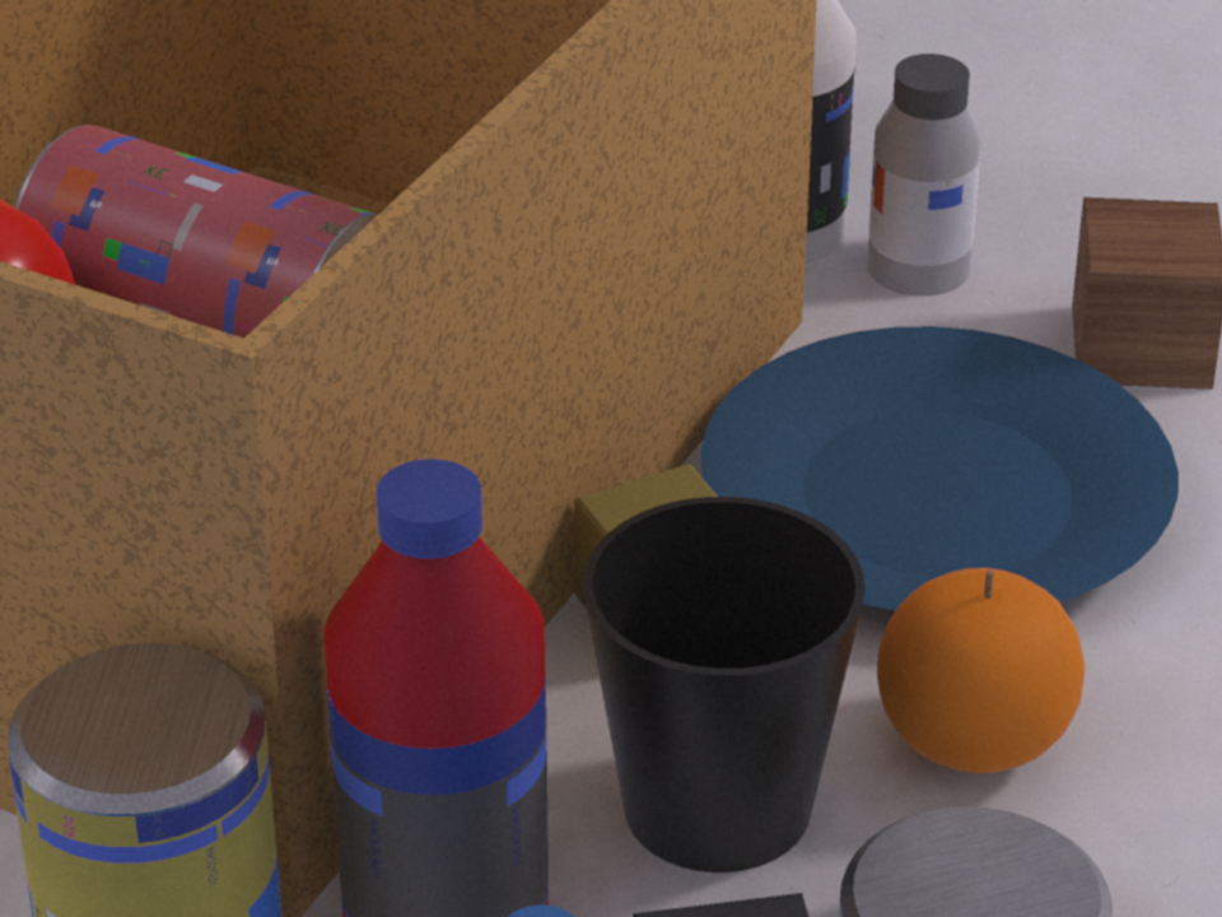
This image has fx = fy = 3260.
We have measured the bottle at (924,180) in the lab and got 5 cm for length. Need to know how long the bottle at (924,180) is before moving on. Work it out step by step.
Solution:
Actual span: about 5.0 cm (given)
So the length is 5.0 cm.
